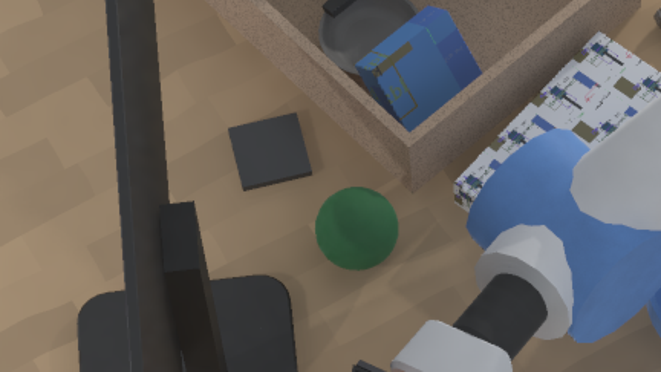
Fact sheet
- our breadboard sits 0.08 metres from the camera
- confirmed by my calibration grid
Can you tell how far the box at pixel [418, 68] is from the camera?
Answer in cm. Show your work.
True size ≈ 8.8 cm
Endpoints: (377, 102), (460, 35)
Size in the image = √((460 - 377)² + (102 - 35)²) = 107 px
Focal length ≈ 3310 px
Distance from the camera = focal length × true size / size in the image = 3310 × 8.8 / 107 = 272.2 cm
